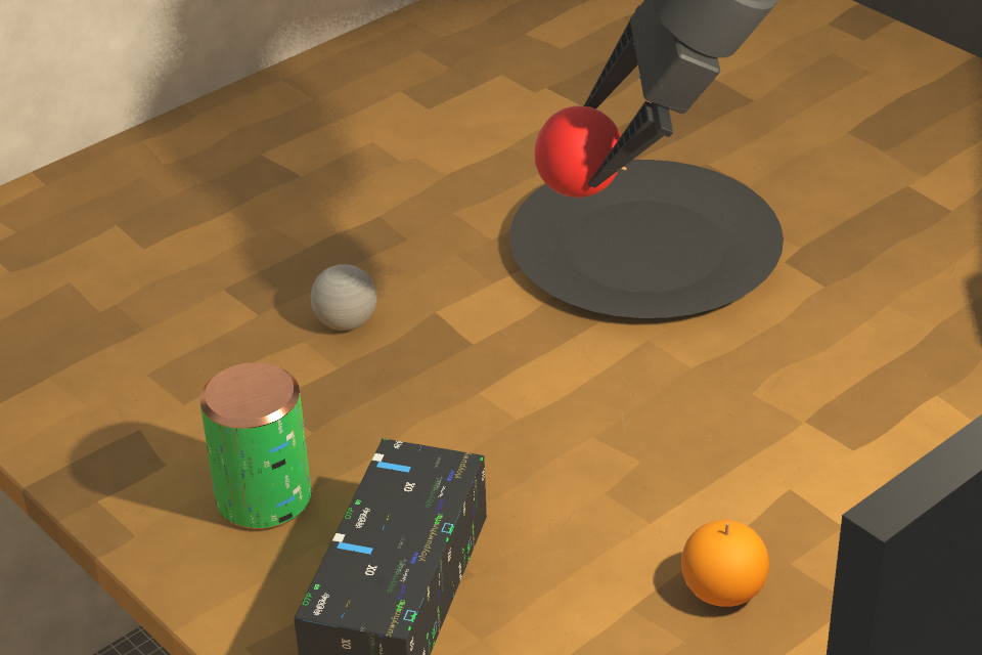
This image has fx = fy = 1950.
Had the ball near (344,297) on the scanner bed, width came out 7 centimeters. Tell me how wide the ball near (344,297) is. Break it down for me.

Real size ~ 7.0 cm (given)
No estimate is needed, so the answer is 7.0 cm.
